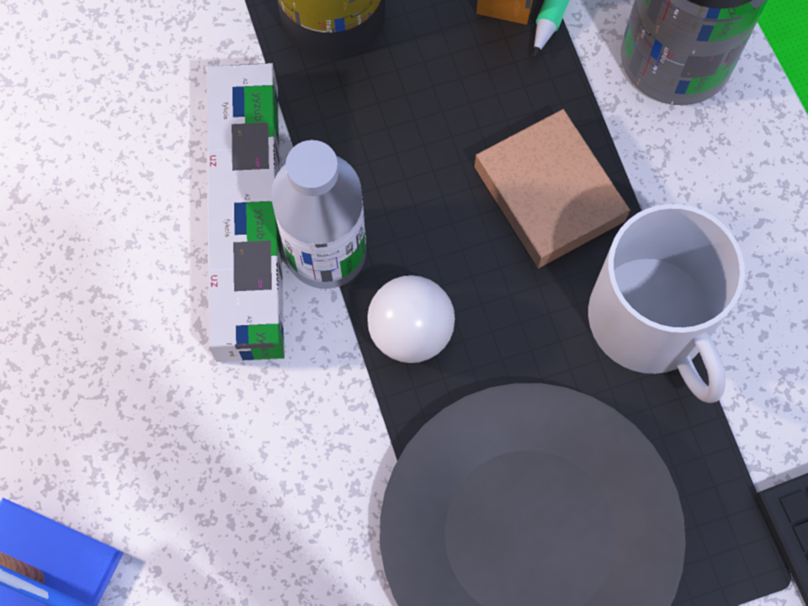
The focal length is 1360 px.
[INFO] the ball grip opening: 5.5 centimetres
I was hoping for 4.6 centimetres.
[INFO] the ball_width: 5.5 centimetres
